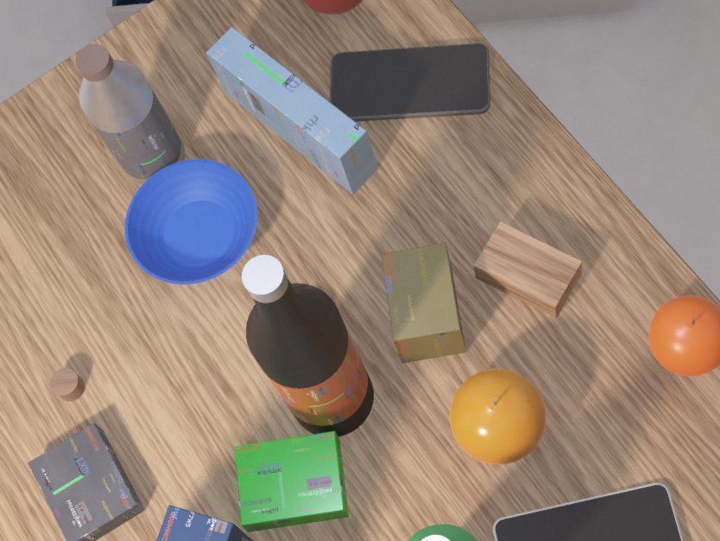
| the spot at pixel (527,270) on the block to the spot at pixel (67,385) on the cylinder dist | 0.43 metres |
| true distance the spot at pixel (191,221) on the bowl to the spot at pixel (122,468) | 0.25 metres |
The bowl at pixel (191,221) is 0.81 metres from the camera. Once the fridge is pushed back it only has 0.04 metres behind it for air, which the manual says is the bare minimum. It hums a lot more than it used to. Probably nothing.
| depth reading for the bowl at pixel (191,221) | 0.81 metres |
